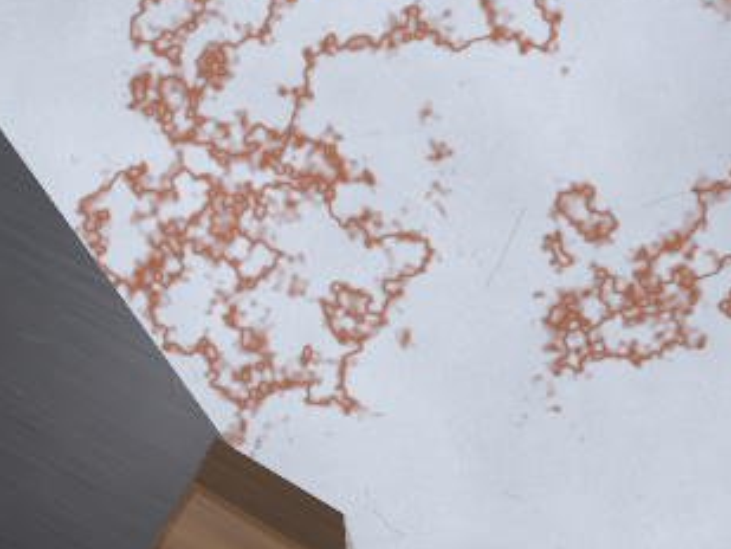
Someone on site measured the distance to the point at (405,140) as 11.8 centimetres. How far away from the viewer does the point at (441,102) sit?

The depth is 11.8 centimetres.

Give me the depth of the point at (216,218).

The camera is 11.7 centimetres from the point at (216,218).

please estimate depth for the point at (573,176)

The camera is 12 centimetres from the point at (573,176).

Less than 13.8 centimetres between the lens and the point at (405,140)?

Yes.

